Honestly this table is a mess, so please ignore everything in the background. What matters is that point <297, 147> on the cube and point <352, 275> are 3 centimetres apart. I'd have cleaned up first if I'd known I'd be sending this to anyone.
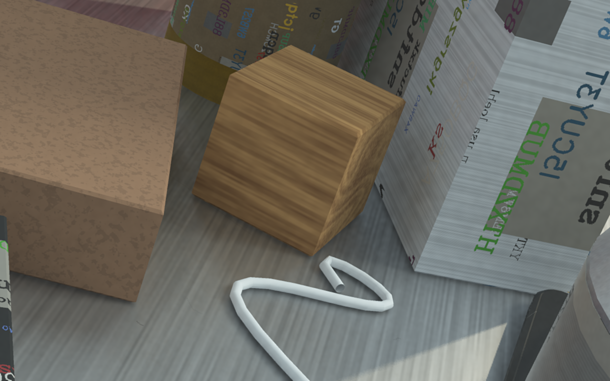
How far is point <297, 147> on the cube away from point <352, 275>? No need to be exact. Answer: 3 centimetres
